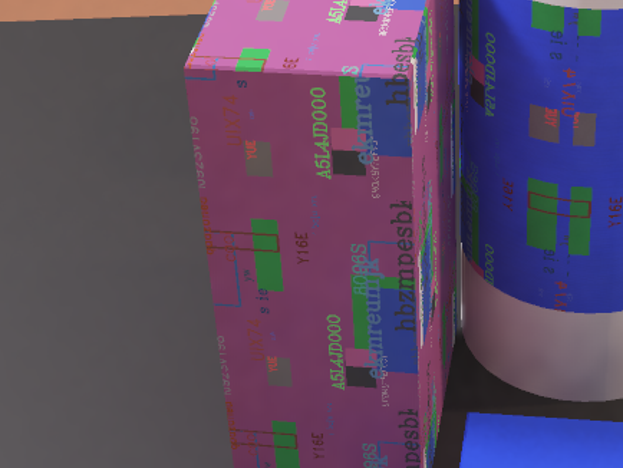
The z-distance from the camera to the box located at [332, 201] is 47.7 cm.
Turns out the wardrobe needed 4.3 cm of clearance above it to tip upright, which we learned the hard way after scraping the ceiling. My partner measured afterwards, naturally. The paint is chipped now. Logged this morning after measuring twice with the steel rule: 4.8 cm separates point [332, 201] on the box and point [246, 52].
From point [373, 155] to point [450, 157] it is 10 cm.
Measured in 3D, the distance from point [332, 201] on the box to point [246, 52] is 4.8 cm.
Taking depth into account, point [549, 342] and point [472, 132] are 7.8 cm apart.
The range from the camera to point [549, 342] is 57.1 cm.
